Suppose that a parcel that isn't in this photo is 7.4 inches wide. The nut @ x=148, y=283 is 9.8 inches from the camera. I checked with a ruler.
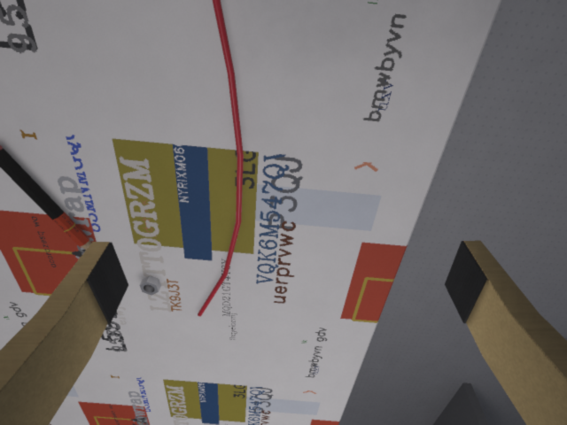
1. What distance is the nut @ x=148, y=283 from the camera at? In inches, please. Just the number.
9.8
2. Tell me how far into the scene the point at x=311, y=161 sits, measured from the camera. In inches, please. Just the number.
7.7
